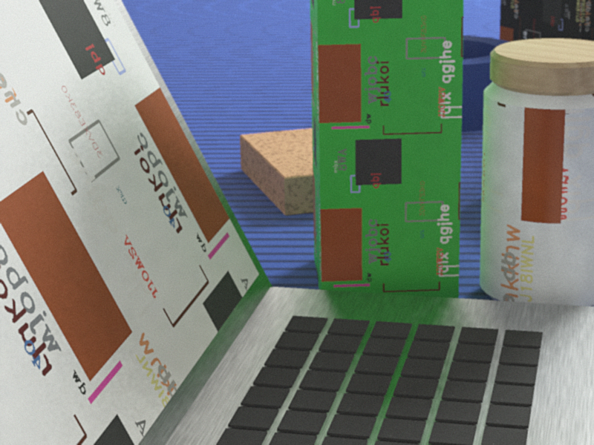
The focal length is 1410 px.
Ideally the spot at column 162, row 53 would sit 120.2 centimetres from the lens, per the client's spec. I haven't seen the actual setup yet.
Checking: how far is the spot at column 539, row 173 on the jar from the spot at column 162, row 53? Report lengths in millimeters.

691

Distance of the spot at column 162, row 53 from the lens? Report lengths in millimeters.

1273

